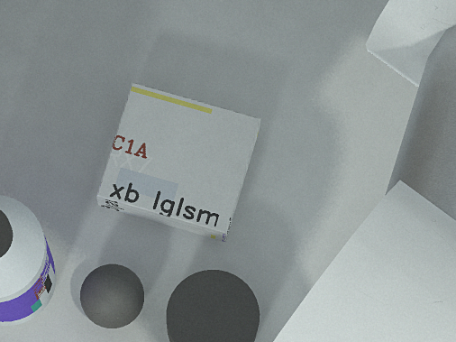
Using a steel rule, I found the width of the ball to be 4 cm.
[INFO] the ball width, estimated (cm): 4
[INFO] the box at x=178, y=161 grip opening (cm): 9
